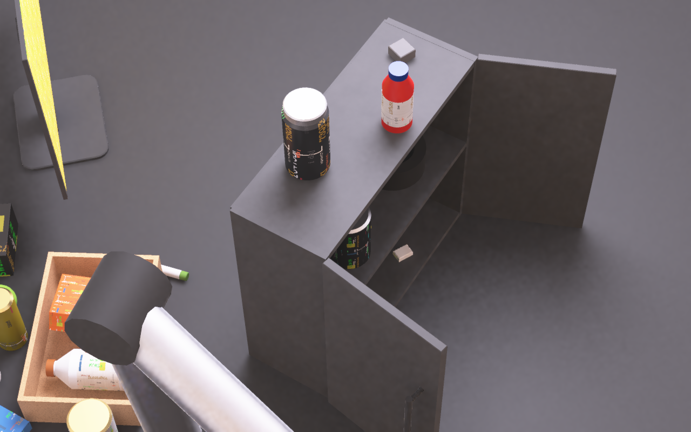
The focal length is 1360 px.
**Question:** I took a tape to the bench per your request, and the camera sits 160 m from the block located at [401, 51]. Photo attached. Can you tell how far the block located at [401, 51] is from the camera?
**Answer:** That 160 m doesn't fit this picture. I'd estimate 2.21 m.

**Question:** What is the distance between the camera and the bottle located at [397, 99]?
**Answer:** 2.07 m

